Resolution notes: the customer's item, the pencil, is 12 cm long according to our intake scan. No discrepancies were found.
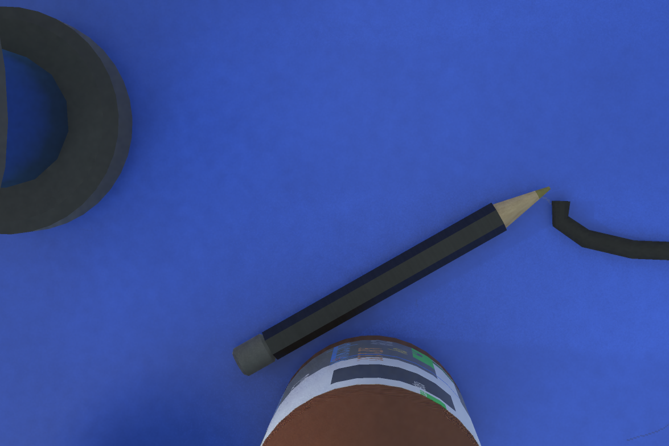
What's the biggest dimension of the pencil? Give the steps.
Actual size ≈ 12.0 cm (from the question)
So the length is 12.0 cm.
